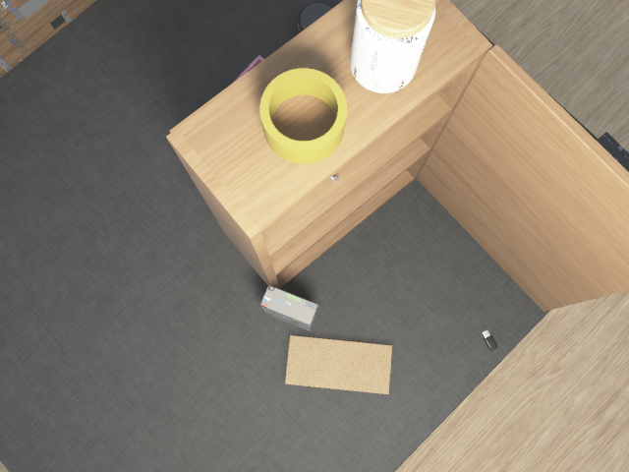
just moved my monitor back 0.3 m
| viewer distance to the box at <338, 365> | 1.181 m |
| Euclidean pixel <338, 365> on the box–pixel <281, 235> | 0.389 m |
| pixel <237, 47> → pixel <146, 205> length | 0.383 m |
